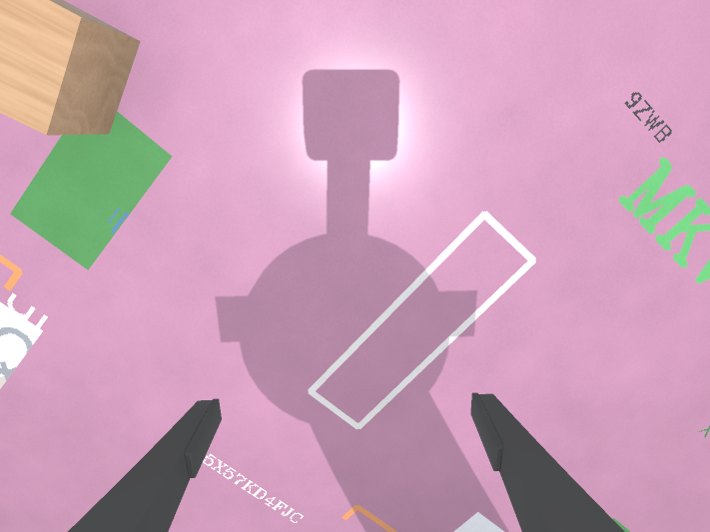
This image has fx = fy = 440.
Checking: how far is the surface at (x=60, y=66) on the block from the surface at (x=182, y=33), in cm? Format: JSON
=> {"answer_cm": 5.1}
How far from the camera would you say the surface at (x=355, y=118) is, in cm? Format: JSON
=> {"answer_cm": 18.5}
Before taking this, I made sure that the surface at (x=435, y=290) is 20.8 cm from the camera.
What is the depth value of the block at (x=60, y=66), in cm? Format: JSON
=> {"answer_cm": 14.2}
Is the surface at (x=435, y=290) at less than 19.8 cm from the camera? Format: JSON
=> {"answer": false}
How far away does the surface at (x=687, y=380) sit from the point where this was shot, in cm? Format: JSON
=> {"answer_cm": 22.3}
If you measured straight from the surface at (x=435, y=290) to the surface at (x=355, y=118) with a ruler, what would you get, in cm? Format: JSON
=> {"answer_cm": 8.6}
